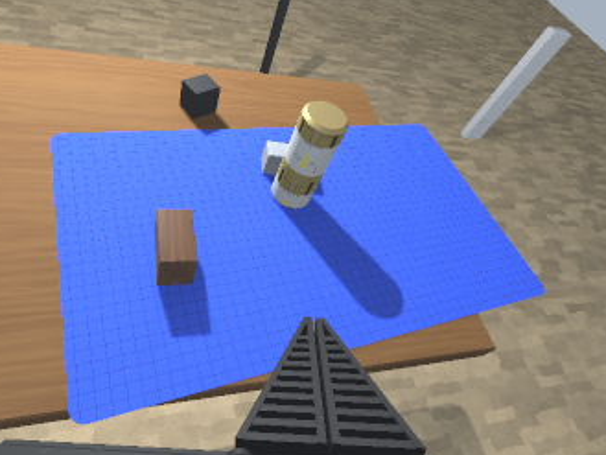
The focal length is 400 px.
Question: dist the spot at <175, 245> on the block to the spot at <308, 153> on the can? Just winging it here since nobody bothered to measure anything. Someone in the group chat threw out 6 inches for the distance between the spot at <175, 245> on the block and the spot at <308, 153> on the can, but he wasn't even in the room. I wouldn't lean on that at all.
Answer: about 7 inches

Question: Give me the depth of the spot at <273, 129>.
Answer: about 24 inches

